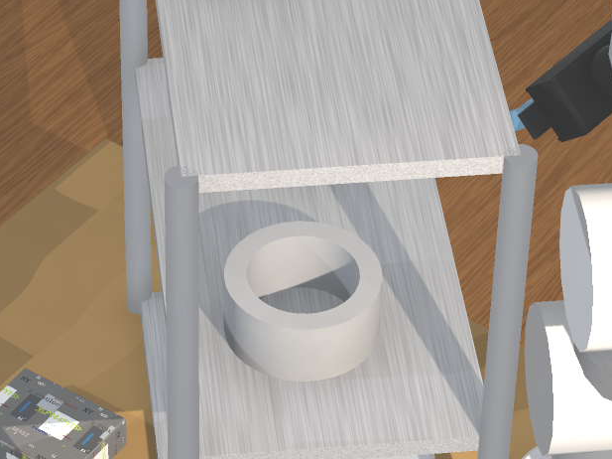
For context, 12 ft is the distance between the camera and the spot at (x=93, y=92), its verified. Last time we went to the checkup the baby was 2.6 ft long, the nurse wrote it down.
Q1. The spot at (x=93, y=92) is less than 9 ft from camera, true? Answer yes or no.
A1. no

